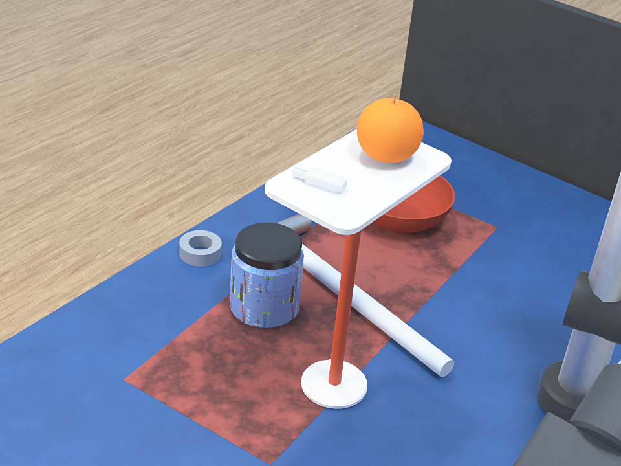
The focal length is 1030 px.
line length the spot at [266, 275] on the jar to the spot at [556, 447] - 51.5 cm
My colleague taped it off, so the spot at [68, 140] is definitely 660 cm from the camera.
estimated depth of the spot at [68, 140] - 660 cm
